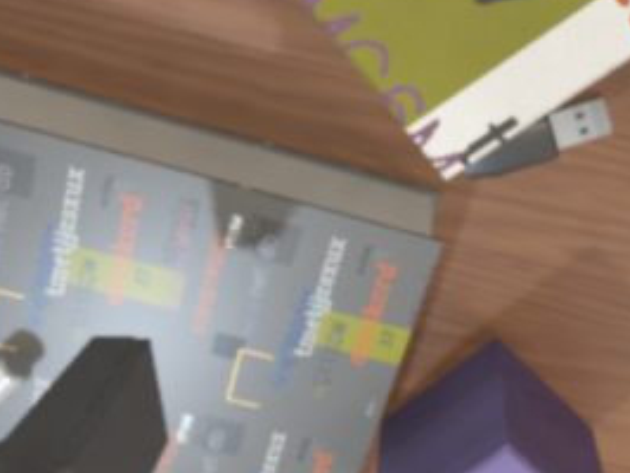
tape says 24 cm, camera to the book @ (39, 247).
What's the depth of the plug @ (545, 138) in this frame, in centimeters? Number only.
22
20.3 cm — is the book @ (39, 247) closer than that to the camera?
No
